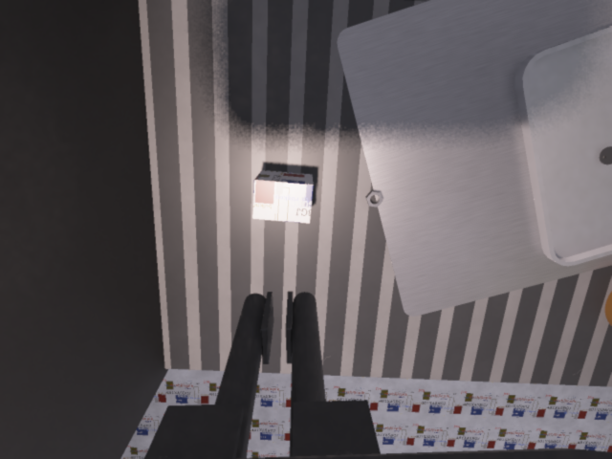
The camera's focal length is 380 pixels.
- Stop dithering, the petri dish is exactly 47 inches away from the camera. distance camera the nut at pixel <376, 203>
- roughly 19.6 inches
